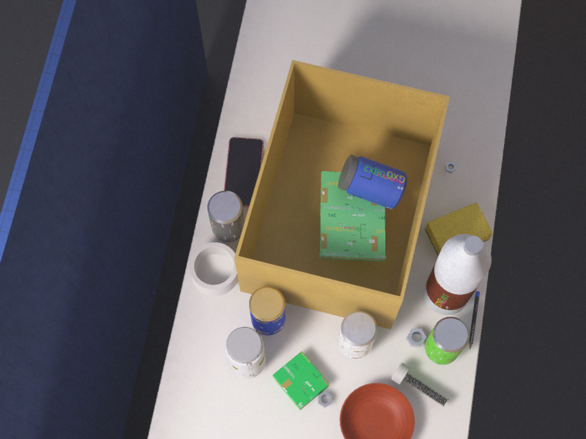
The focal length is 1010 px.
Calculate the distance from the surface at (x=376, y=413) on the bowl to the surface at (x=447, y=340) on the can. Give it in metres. About 0.2 m
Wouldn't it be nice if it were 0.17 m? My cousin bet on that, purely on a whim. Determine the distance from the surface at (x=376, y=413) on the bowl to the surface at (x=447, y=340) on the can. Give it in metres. About 0.2 m
